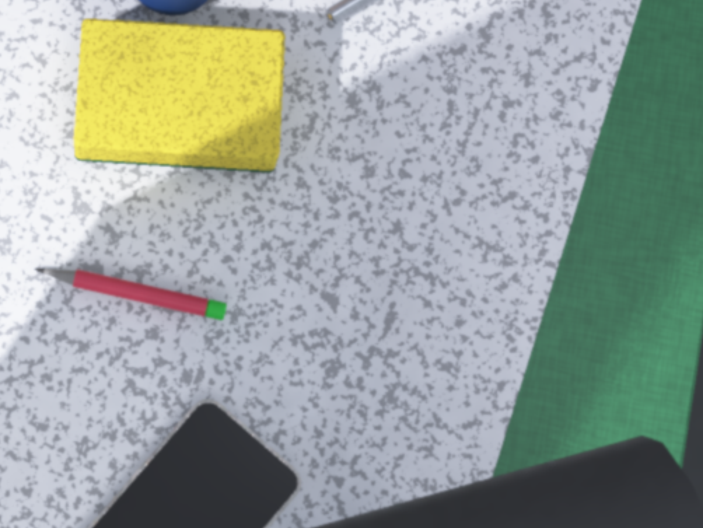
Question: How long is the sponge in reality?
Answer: I'd put the sponge at 0.11 m.

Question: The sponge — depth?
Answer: The camera is 1.41 m from the sponge.

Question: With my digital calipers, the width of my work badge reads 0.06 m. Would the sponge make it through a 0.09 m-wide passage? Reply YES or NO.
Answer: YES

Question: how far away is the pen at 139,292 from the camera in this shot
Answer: Looks like 1.42 m.

